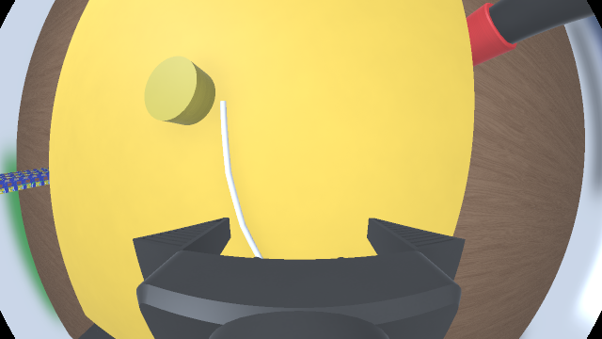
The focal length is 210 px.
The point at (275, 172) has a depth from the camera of 20 cm.
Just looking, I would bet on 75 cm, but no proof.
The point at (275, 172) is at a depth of 20 cm.
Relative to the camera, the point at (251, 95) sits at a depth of 19 cm.
